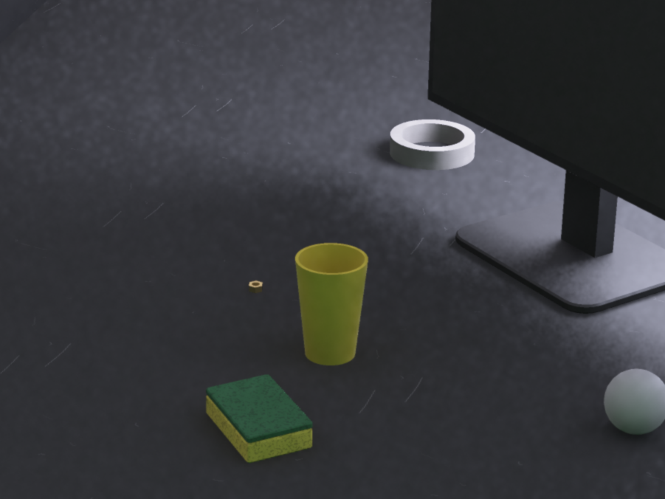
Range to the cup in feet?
5.4

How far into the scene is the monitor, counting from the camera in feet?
5.8

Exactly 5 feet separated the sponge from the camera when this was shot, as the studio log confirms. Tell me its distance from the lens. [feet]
5

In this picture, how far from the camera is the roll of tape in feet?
6.9

